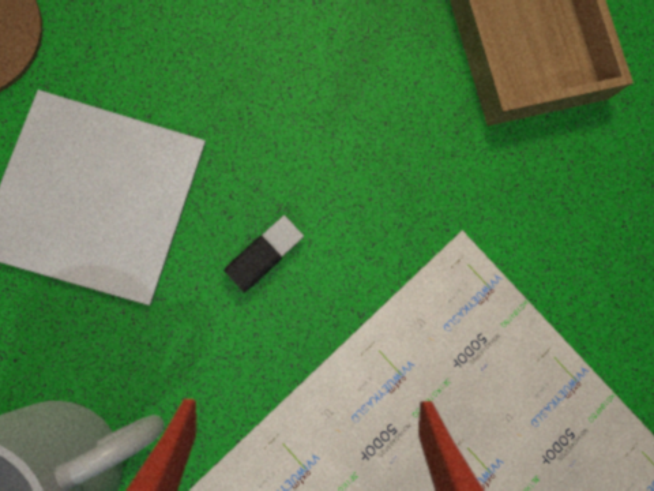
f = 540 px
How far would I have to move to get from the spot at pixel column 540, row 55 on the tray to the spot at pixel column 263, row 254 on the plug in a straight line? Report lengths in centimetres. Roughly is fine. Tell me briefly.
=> About 21 centimeters.
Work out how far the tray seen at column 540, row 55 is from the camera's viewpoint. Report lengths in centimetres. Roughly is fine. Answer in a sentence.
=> I'd estimate 34 centimeters.
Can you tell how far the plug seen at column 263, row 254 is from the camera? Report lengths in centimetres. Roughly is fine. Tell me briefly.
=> Approximately 30 centimeters.
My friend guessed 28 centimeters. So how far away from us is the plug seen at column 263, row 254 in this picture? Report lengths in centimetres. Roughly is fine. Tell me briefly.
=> Looks like 30 centimeters.
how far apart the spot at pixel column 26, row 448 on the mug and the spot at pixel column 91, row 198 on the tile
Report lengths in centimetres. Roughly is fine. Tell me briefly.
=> Approximately 14 centimeters.
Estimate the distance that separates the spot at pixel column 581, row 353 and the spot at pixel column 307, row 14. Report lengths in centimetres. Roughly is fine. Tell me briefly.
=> roughly 26 centimeters
